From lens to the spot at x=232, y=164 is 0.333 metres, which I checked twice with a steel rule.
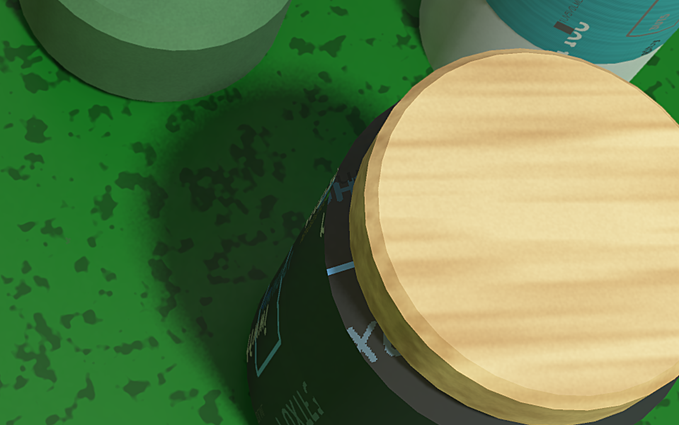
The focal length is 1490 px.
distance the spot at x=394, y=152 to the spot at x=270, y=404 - 0.078 metres.
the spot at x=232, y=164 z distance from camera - 0.333 metres.
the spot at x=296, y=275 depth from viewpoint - 0.268 metres.
